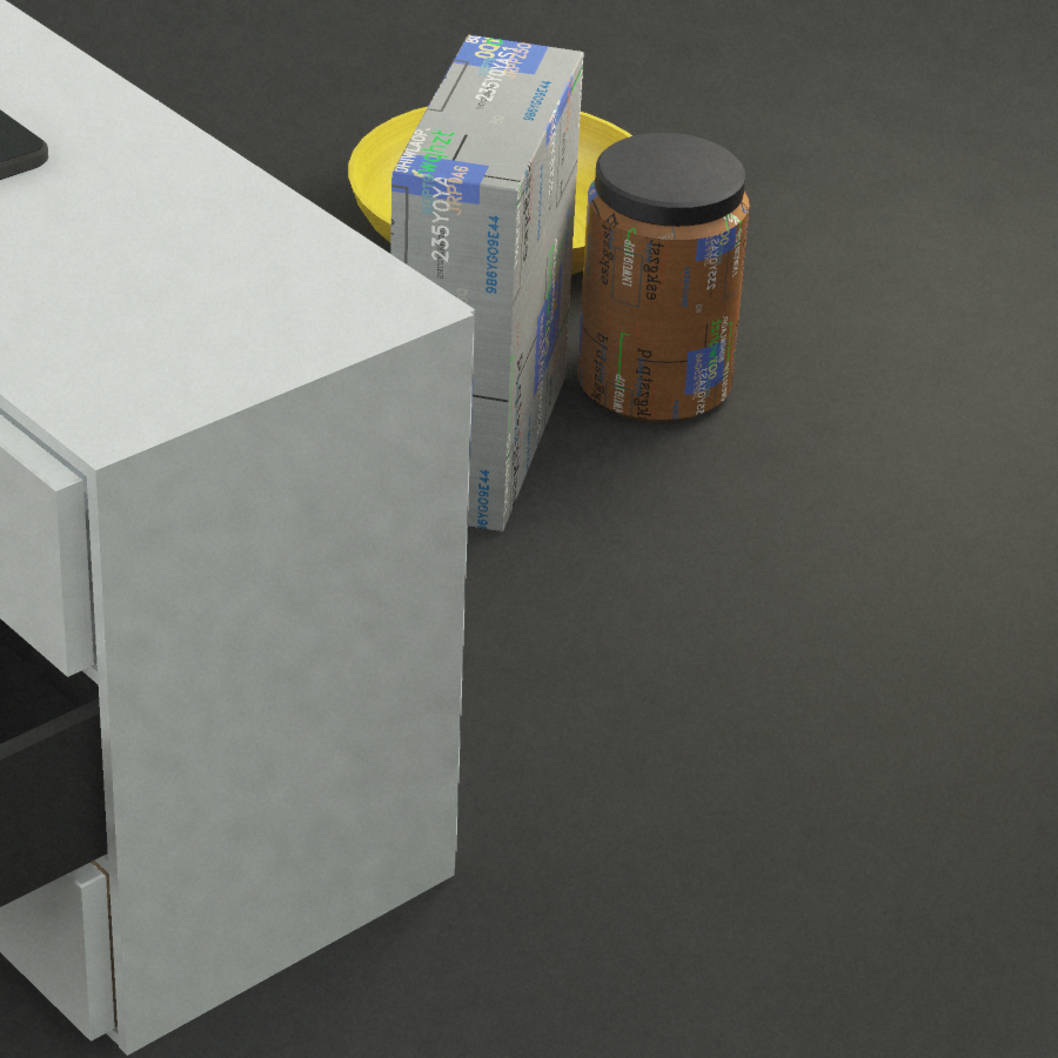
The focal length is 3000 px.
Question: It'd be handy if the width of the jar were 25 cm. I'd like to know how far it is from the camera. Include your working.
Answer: Actual span ~ 8.7 cm
Edges: (584, 272), (741, 282)
Span in the image = sqrt((741 - 584)**2 + (282 - 272)**2) = 157 px
Distance from the camera = focal length * actual span / span in the image = 3000 * 8.7 / 157 = 166.2 cm
